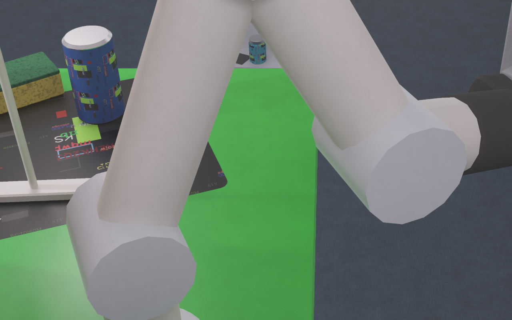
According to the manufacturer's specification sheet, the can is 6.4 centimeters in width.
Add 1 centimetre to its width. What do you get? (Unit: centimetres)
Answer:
That comes to 7.4 centimetres.
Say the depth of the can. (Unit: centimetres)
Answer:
96.5 centimetres.
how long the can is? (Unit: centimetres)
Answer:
13.3 centimetres.
